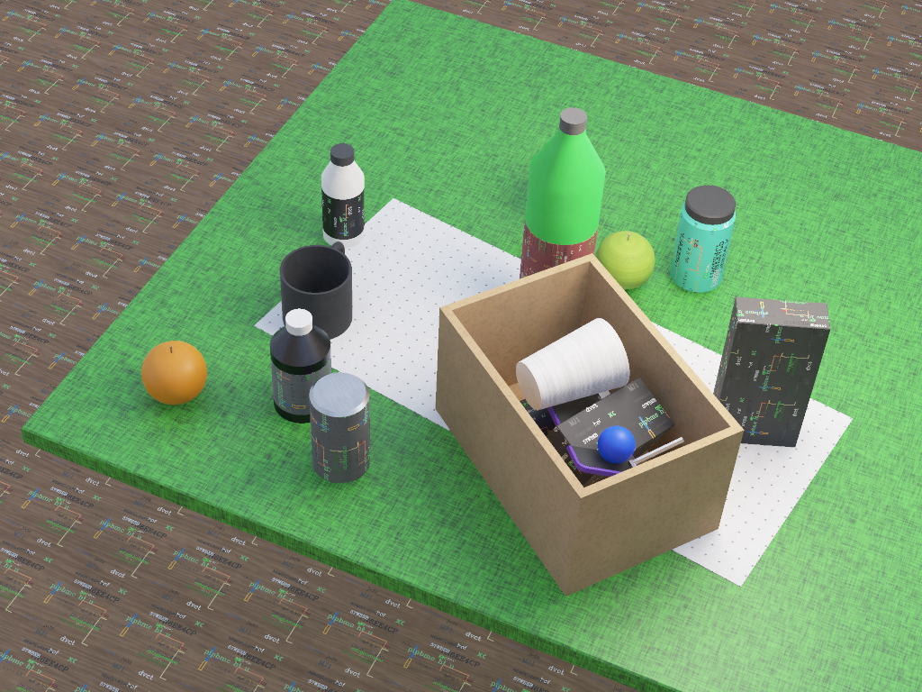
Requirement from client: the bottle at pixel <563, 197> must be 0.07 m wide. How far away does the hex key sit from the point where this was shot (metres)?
About 1.68 m.
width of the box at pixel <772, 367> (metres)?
About 0.11 m.
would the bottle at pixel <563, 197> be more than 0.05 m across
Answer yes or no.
Yes.
